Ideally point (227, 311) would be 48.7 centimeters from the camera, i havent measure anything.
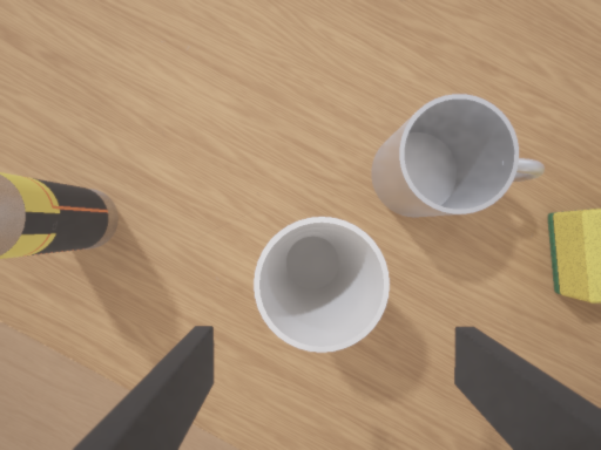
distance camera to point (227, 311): 29 centimeters
